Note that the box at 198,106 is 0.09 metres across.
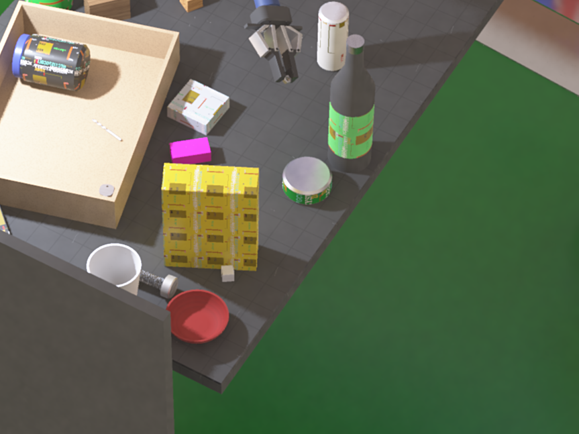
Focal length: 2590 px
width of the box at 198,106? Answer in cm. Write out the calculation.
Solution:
Real size = 9.0 cm (from the question)
So the width is 9.0 cm.
